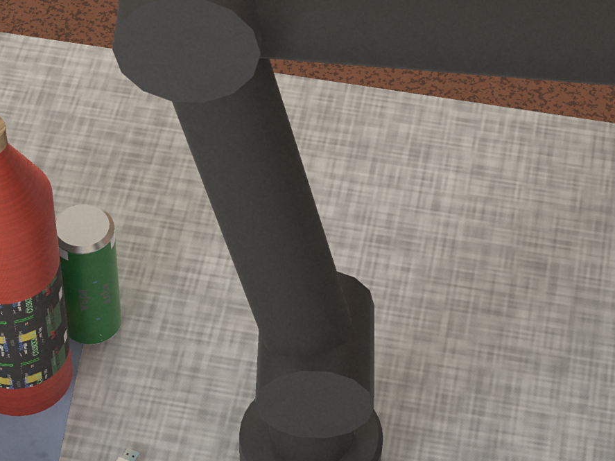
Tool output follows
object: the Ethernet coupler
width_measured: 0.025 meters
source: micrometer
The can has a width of 0.05 meters.
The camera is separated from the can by 1.56 meters.
